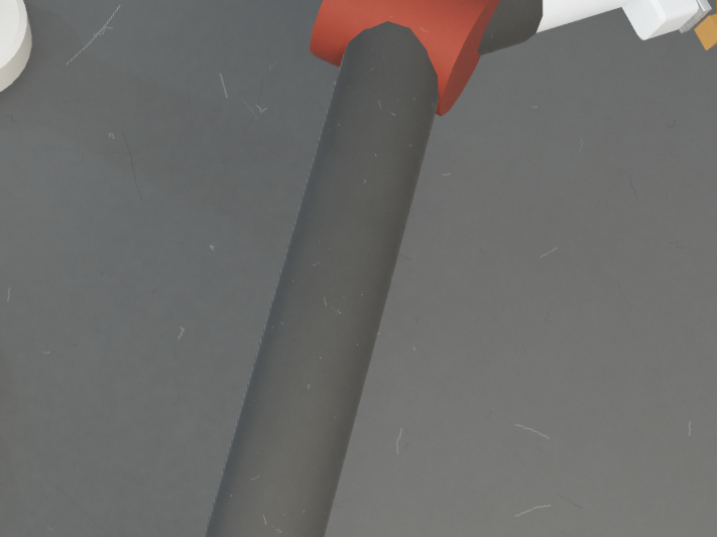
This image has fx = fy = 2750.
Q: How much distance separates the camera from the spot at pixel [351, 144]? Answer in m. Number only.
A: 1.31
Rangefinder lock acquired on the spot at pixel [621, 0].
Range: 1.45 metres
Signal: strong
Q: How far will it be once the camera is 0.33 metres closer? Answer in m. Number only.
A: 1.12
